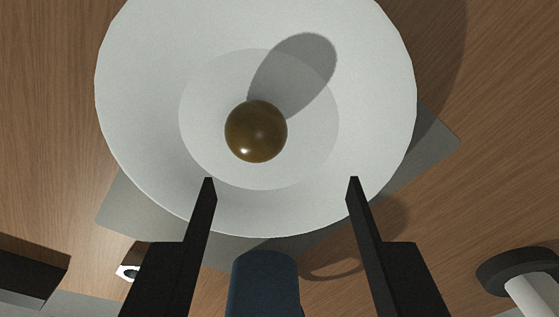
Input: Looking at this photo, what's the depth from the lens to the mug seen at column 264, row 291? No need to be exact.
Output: 0.26 meters.
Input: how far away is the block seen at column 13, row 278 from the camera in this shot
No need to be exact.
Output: 0.29 meters.
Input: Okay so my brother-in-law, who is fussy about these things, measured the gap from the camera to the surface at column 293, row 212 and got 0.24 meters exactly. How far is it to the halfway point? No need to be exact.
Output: 0.12 meters.
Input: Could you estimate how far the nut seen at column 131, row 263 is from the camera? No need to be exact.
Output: 0.29 meters.
